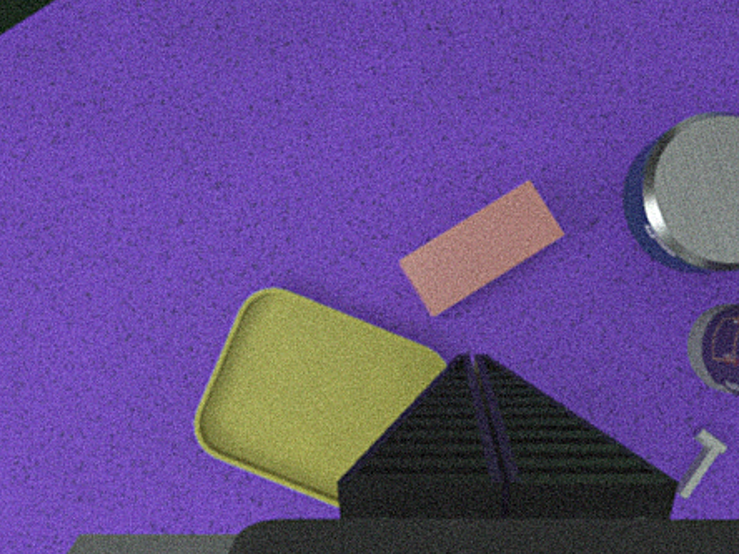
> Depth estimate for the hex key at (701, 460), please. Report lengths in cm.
About 30.7 cm.
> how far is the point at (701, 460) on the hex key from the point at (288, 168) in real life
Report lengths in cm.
About 28.3 cm.
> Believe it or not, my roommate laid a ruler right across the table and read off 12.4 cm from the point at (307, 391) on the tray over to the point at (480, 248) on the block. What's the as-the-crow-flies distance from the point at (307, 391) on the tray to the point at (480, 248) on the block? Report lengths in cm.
12.4 cm.
